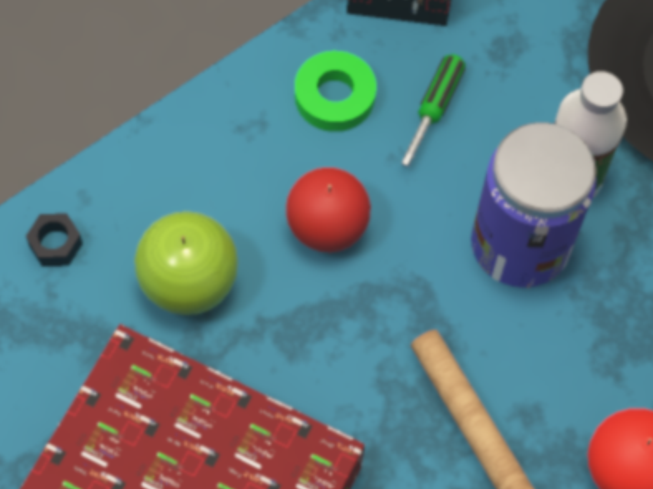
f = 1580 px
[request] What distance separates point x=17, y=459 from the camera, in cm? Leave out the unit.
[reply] 121.5
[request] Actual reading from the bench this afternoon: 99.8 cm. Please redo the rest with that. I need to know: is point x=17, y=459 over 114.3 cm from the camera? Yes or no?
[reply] no
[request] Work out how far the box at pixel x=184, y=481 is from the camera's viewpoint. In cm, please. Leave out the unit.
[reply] 94.3
